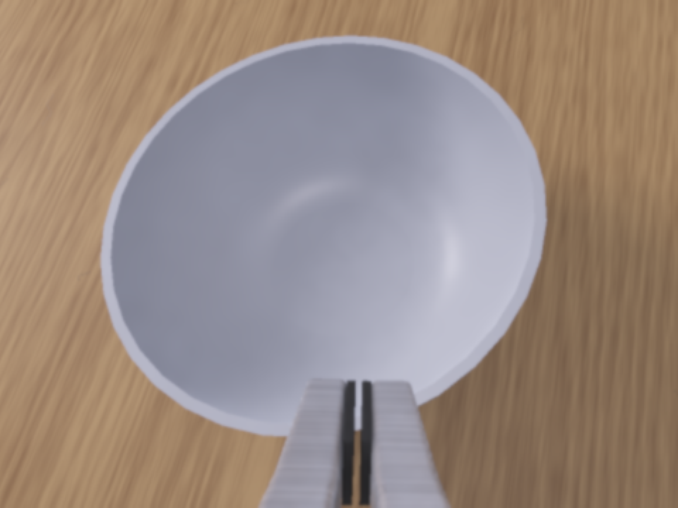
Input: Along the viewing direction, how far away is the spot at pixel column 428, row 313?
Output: Depth: 7.9 inches.
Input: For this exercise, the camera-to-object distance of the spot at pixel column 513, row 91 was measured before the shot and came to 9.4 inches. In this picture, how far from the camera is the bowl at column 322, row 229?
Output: The camera is 8.8 inches from the bowl at column 322, row 229.
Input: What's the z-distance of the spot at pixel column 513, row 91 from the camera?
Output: 9.4 inches.
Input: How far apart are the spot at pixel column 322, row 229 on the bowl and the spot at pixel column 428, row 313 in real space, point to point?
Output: Straight line: 2 inches.
